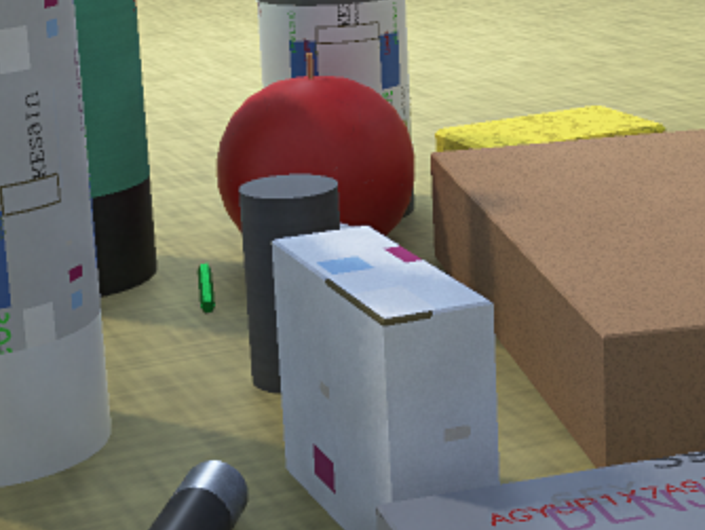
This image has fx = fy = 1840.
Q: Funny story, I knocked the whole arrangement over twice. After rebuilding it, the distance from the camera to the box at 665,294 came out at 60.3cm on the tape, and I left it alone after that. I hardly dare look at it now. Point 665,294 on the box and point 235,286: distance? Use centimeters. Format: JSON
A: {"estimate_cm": 25.7}
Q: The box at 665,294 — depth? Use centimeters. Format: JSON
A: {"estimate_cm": 60.3}
